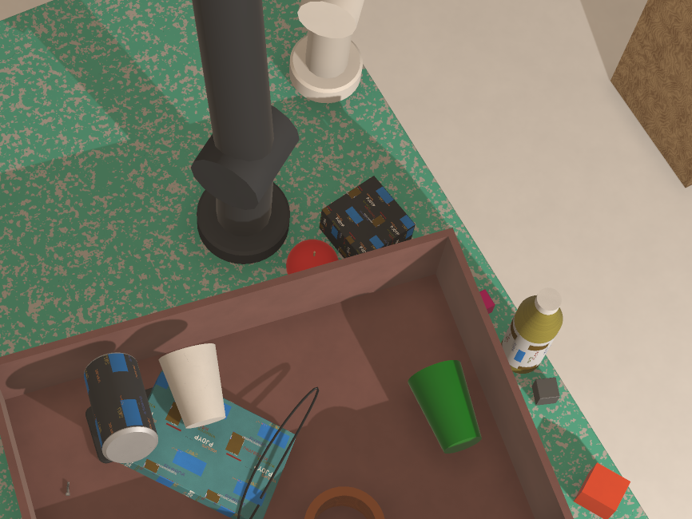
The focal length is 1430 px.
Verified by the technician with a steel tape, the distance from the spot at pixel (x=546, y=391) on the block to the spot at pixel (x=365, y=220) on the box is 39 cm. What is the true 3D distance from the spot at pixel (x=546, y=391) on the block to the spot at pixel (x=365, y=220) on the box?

39 cm

